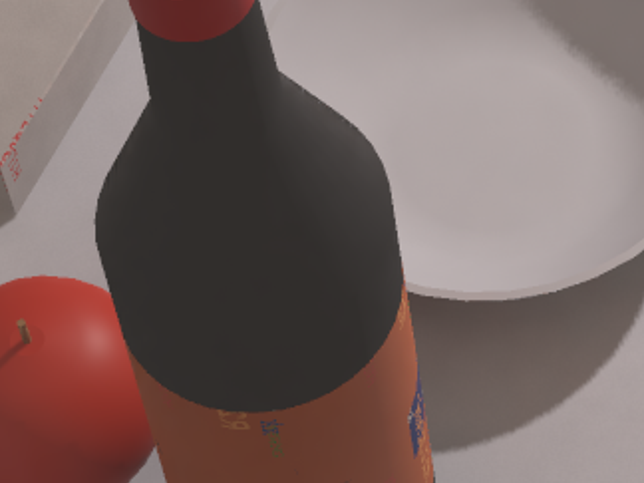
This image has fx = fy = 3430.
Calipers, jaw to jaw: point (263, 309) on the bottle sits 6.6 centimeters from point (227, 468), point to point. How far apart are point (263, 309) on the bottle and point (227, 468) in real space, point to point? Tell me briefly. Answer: Straight line: 6.6 centimeters.
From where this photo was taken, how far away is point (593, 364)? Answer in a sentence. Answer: It's 86.8 centimeters away.
